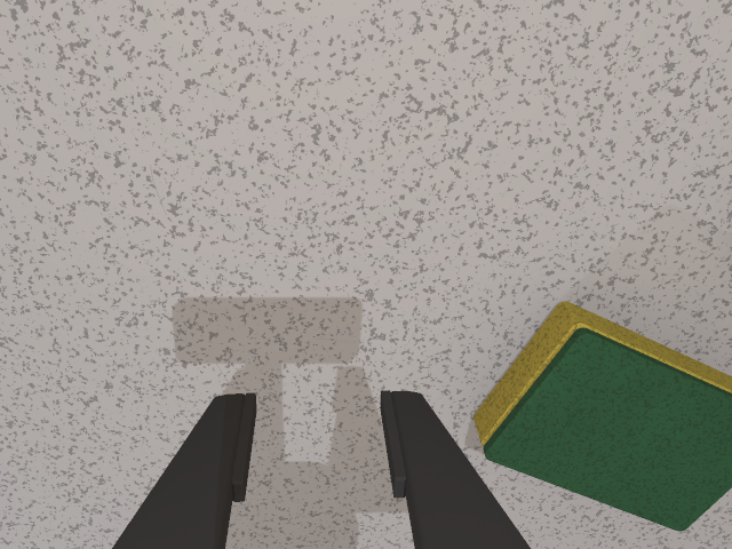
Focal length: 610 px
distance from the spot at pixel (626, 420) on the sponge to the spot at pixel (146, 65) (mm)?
About 222 mm, straight-line.
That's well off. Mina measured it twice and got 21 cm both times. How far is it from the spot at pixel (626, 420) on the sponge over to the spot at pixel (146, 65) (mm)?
Based on your figure, 210 mm.
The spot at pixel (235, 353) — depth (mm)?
The camera is 239 mm from the spot at pixel (235, 353).
